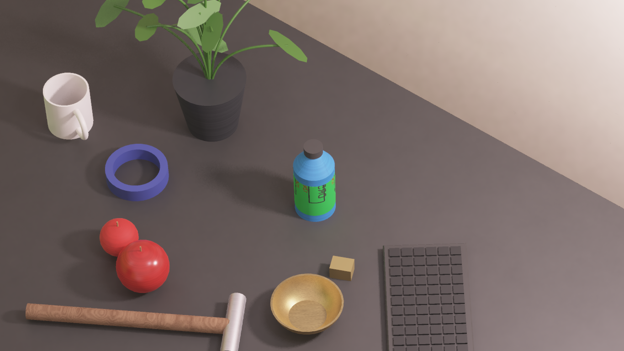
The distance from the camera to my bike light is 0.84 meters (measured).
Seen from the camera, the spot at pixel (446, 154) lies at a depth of 4.14 meters.
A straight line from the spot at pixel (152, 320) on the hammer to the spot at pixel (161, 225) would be 0.21 meters long.
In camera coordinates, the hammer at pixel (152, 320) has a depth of 3.91 meters.
